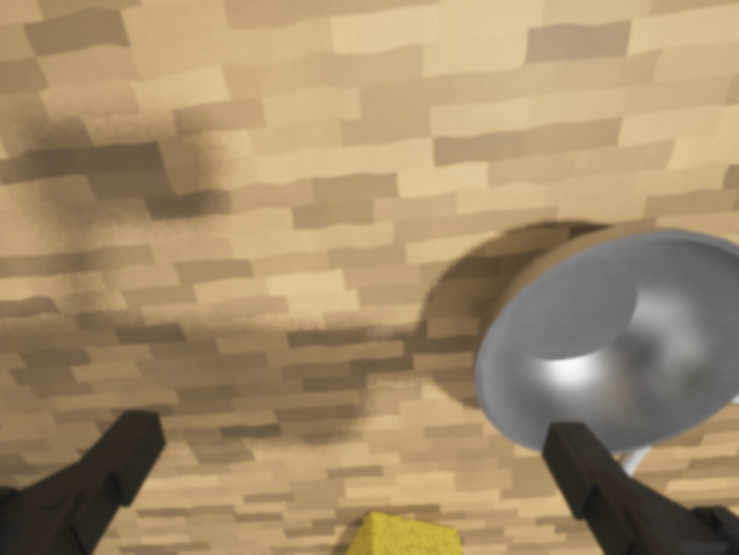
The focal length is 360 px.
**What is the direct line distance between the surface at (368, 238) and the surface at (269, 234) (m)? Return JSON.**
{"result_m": 0.044}

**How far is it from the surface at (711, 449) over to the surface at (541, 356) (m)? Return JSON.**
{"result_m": 0.141}

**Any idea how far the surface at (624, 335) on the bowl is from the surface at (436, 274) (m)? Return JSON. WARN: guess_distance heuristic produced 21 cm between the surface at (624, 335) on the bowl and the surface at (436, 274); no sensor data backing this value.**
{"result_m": 0.097}

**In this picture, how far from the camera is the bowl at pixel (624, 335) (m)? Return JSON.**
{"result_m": 0.181}

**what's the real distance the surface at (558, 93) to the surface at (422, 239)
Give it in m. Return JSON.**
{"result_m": 0.074}

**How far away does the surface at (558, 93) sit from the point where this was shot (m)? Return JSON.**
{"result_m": 0.133}

